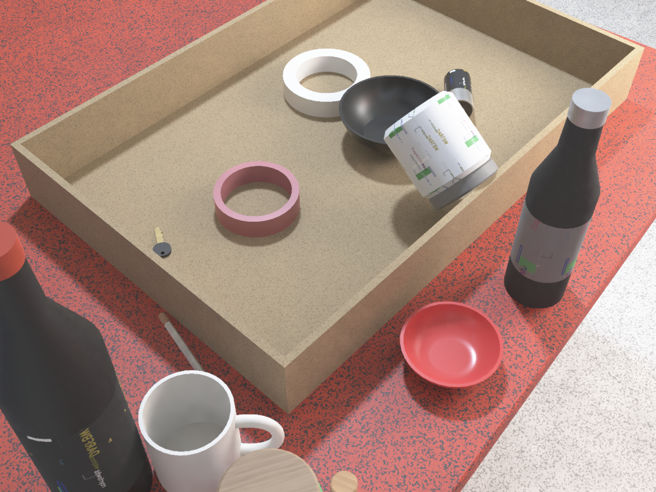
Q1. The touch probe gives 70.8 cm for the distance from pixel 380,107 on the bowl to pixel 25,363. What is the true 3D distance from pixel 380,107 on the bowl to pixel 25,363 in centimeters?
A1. 70.8

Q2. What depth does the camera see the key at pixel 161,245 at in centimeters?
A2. 98.2

